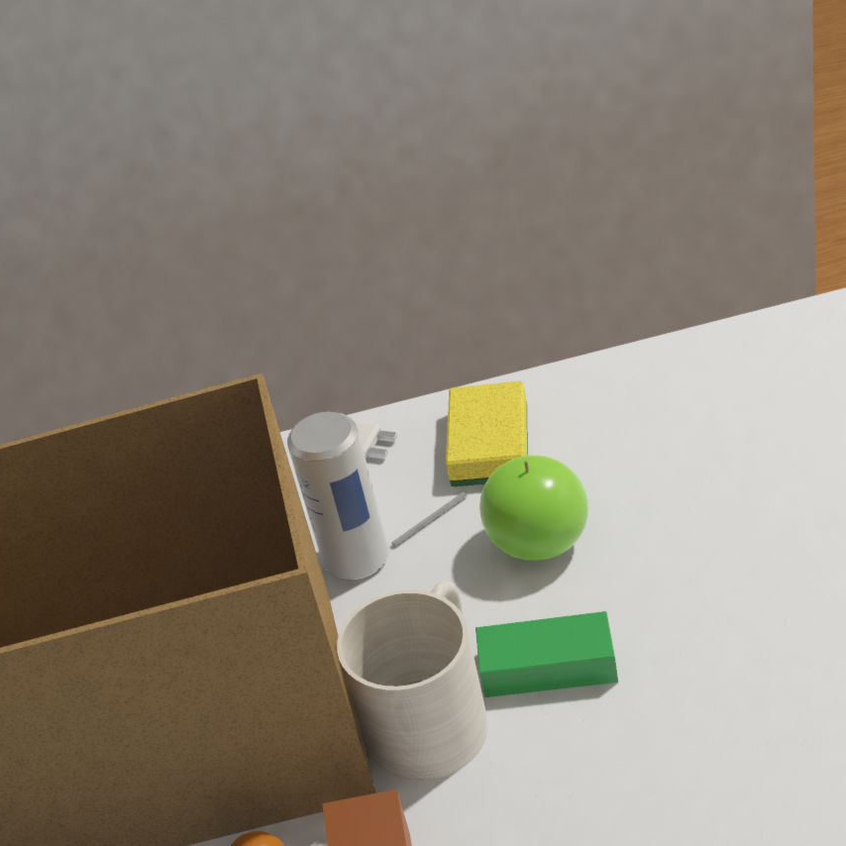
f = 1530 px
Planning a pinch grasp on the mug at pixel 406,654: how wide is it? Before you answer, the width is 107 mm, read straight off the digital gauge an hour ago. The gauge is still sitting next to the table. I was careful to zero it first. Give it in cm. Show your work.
Physical span ≈ 10.7 cm (from the question)
No estimate is needed, so the answer is 10.7 cm.
